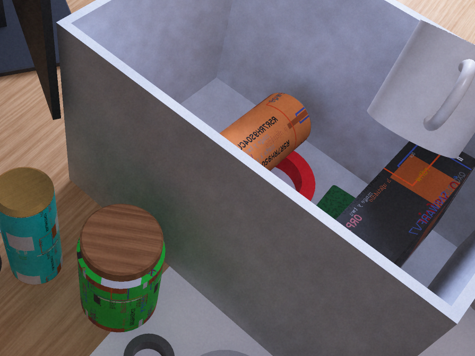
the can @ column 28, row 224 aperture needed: 51 millimeters
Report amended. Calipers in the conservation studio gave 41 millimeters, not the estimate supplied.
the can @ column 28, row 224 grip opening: 41 millimeters
